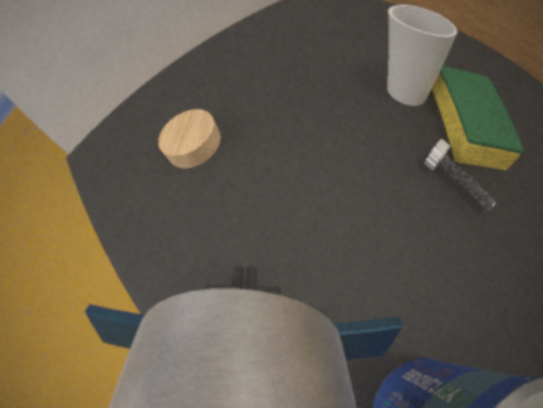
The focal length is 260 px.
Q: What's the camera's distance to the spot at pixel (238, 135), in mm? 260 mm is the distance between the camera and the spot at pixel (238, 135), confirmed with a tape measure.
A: 260 mm
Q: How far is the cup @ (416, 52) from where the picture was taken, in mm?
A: about 181 mm
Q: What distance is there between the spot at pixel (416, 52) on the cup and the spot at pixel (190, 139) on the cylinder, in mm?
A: about 233 mm
